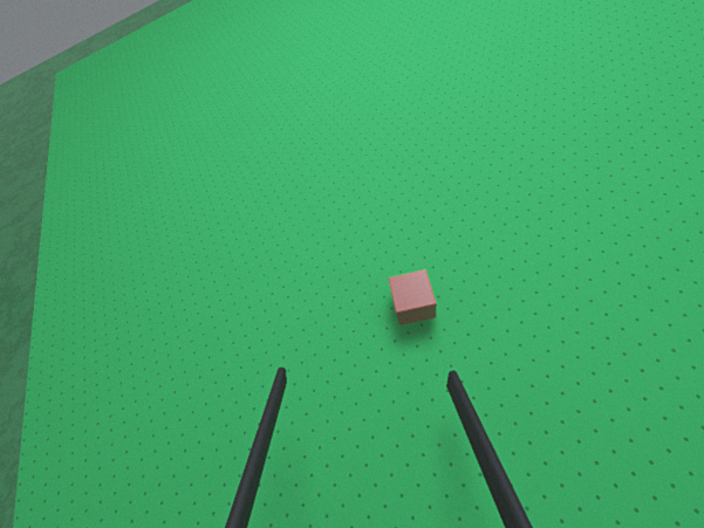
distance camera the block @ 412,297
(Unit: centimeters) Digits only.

17.4

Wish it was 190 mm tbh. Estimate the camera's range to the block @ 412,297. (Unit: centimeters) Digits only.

17.4

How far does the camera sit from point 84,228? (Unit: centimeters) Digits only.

31.2

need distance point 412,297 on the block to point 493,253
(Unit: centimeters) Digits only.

6.8

